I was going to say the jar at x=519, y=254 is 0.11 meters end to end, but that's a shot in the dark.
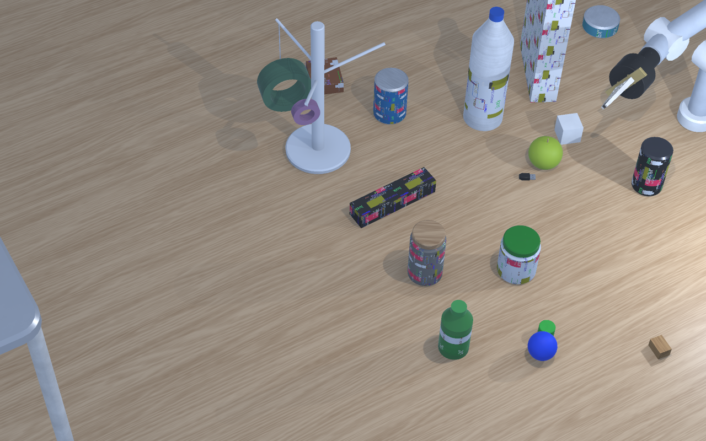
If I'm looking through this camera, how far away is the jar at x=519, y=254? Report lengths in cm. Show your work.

True span ≈ 11.9 cm
Endpoints: (514, 283), (524, 225)
Apparent span = √((524 − 514)² + (283 − 225)²) = 59 px
Focal length ≈ 1320 px
Distance from the camera = focal length × true span / apparent span = 1320 × 11.9 / 59 = 266.2 cm
